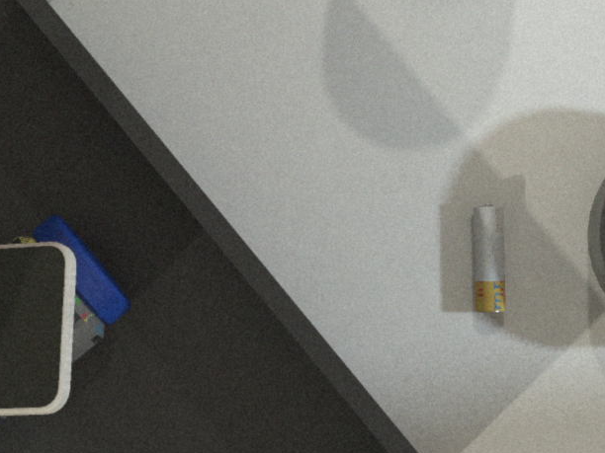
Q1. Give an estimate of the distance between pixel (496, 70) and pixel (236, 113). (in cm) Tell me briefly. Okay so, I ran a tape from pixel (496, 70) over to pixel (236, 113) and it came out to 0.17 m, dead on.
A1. Straight line: 17 centimetres.

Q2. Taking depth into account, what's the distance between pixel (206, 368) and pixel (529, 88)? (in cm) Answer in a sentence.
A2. I get 27.5 centimetres.

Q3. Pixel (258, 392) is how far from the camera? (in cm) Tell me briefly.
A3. Depth: 158 centimetres.

